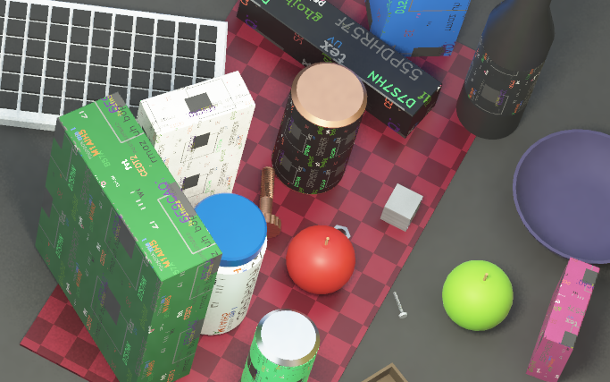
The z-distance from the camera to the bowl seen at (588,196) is 2.8 m.
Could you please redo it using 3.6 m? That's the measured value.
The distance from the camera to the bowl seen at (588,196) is 3.6 m.
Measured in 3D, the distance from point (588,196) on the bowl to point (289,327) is 0.5 m.
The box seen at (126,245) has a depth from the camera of 3.2 m.
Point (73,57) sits 3.6 m from the camera.
